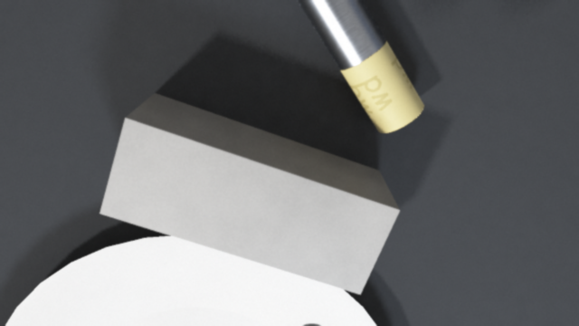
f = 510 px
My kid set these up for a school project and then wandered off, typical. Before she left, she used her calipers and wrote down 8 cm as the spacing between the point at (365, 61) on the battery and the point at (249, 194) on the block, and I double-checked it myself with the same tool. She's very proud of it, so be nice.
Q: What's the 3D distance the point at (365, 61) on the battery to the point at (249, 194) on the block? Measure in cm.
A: 8
